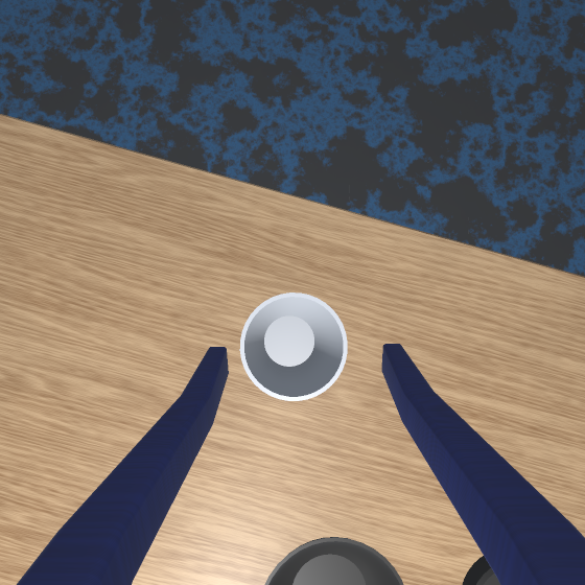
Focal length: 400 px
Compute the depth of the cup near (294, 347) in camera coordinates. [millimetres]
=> approx. 377 millimeters
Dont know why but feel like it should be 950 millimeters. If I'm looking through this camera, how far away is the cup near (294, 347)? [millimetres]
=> approx. 377 millimeters
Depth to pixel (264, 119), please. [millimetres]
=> approx. 1296 millimeters
